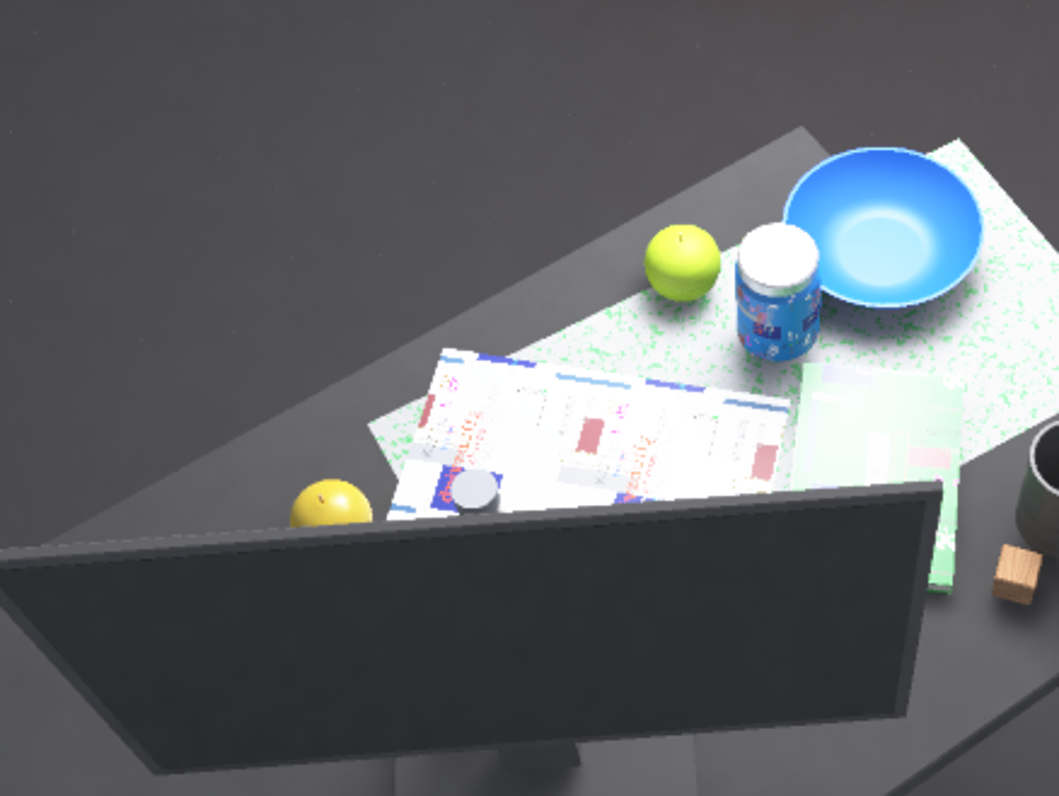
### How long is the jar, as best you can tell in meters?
0.115 m

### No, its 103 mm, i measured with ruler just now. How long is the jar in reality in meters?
0.103 m

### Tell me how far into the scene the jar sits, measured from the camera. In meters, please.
1.207 m

